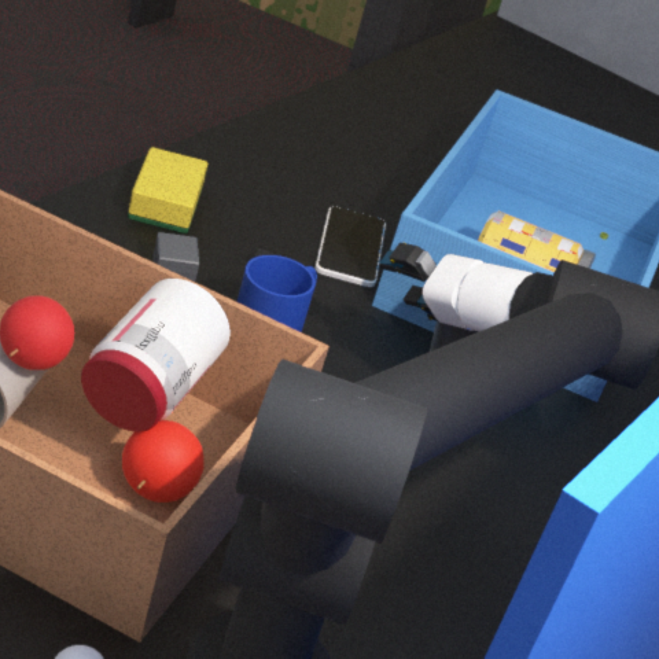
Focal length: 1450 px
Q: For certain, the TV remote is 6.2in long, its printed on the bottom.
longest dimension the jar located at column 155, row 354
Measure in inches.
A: ~5.5in
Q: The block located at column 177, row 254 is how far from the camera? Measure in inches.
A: ~59.7in
